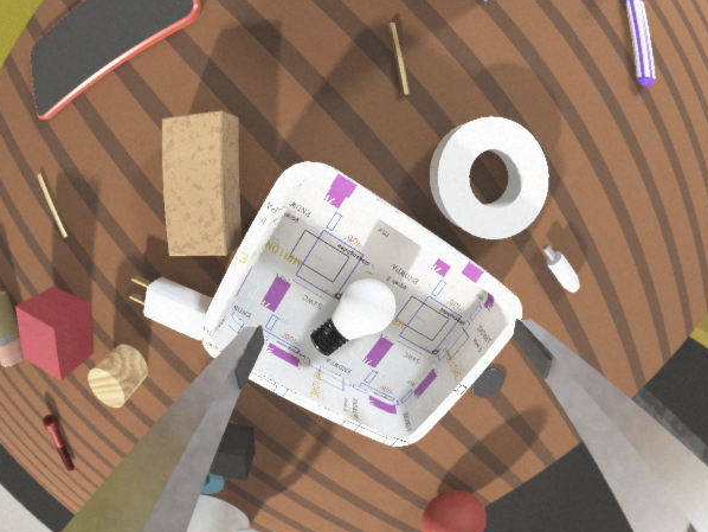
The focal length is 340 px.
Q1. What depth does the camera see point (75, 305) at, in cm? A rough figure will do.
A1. 19 cm

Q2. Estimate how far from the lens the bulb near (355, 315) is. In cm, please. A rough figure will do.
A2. 17 cm

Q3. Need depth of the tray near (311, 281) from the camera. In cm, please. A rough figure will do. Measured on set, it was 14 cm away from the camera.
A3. 14 cm

